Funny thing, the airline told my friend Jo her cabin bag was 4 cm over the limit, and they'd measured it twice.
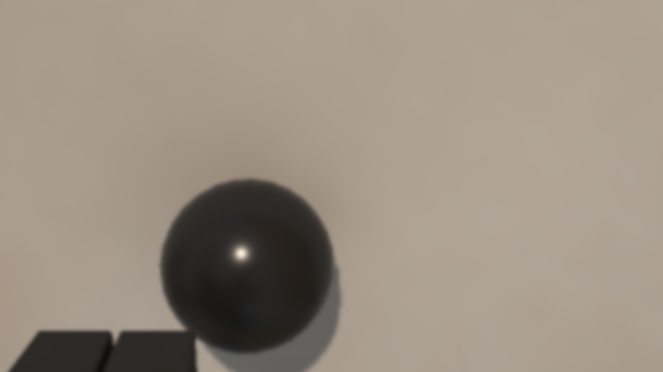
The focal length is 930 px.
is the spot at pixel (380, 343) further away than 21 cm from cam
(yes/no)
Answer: No
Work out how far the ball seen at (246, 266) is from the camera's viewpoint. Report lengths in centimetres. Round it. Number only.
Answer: 13
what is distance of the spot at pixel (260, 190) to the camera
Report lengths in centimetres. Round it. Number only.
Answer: 14
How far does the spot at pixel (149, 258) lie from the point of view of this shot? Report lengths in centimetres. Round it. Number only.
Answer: 16
